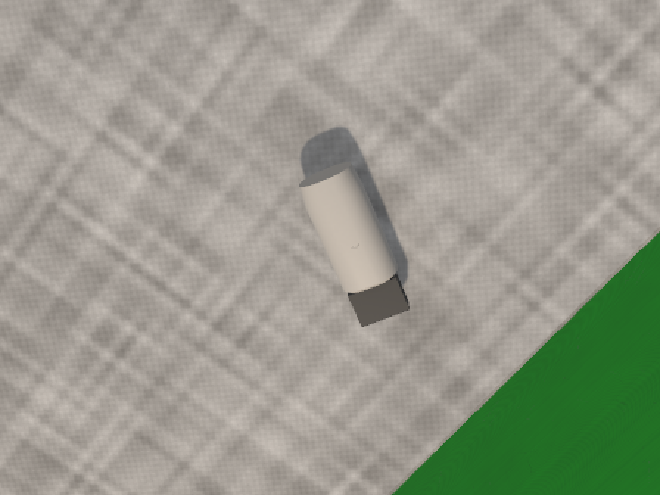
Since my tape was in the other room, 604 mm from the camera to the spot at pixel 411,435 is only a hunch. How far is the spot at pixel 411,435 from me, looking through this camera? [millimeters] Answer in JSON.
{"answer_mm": 228}
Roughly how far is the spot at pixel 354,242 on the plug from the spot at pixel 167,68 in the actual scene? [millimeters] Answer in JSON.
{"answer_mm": 64}
